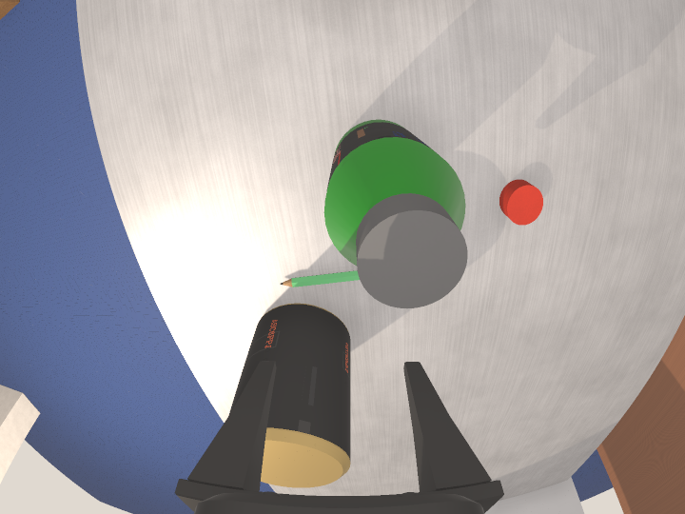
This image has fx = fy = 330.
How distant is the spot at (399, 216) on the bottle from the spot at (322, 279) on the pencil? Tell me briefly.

Straight line: 142 millimeters.

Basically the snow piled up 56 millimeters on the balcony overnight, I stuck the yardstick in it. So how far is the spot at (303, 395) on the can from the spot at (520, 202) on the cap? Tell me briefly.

roughly 168 millimeters

